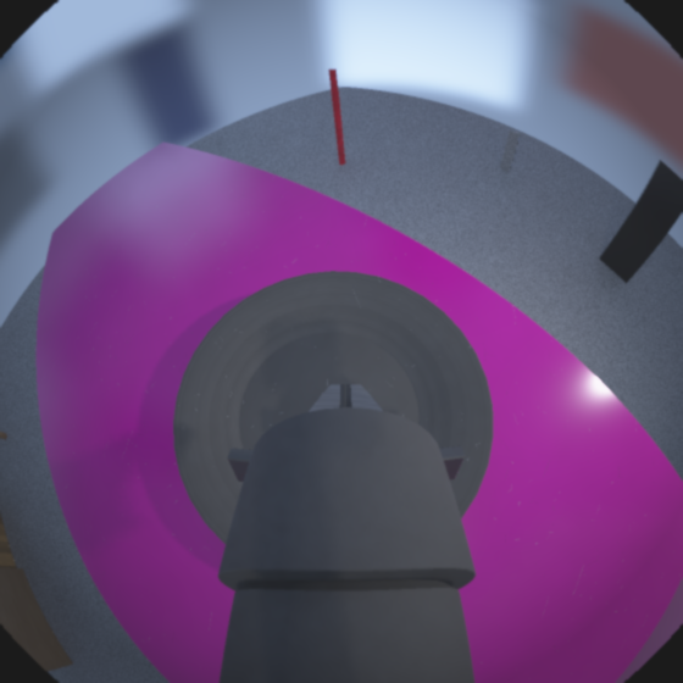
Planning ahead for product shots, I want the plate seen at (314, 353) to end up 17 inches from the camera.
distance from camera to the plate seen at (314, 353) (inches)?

About 8.7 inches.

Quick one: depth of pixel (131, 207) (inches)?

About 16.6 inches.

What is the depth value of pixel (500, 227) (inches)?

About 59.1 inches.

